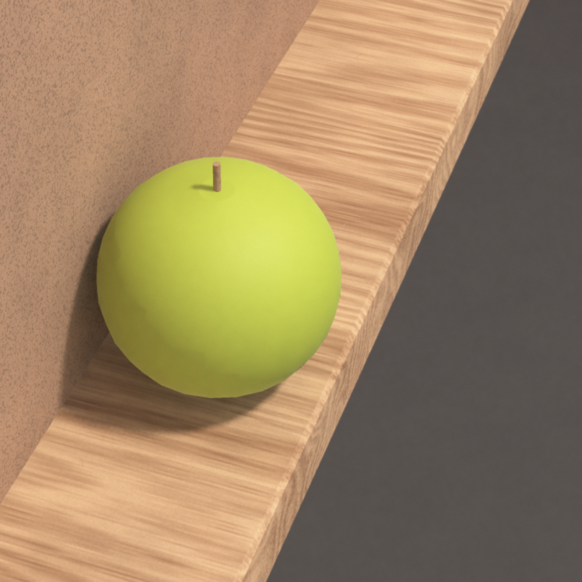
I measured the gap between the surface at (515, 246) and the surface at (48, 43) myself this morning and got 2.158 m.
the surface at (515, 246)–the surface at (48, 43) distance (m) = 2.158
